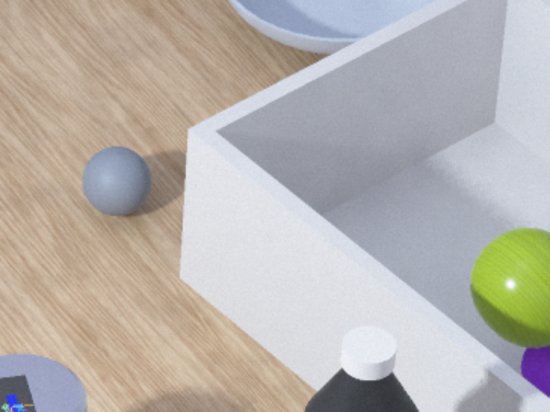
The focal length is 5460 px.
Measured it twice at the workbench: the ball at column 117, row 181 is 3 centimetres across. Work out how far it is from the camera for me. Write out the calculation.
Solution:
Real size ≈ 3.0 cm, as given
Edge pixels: (82, 181), (150, 181)
Apparent size = 150 - 82 = 68 px
Distance = focal length · real size / apparent size = 5460 · 3.0 / 68 = 240.9 cm
